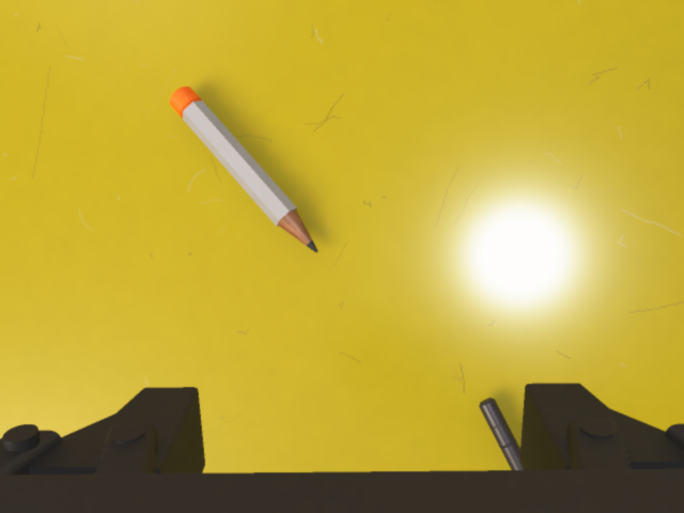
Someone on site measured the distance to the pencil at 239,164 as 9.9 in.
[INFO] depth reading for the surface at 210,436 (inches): 10.1
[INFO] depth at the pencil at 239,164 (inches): 9.9
